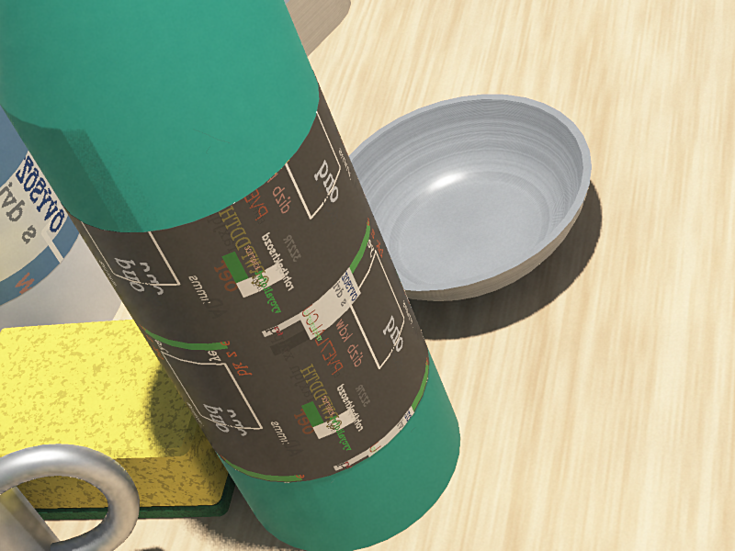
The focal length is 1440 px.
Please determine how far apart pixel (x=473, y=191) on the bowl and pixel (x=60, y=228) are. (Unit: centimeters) 15.7
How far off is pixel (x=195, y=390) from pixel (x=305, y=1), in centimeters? 27.8
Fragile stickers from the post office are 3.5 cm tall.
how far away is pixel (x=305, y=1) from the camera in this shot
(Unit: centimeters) 64.4
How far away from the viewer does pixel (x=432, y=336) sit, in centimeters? 51.5
